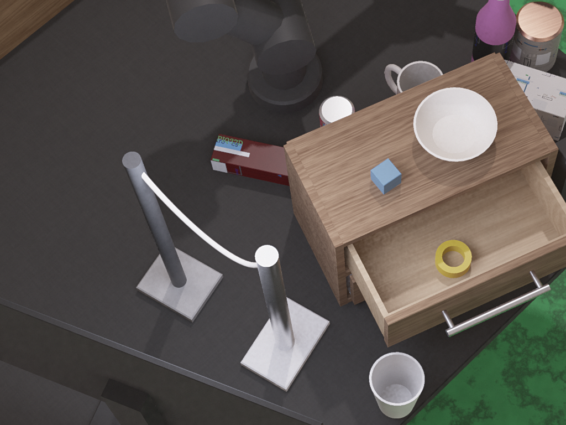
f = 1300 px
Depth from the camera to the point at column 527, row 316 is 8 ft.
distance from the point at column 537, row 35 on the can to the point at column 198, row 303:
2 ft
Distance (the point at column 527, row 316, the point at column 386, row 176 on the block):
3 ft
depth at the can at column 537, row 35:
6 ft
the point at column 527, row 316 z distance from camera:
8 ft
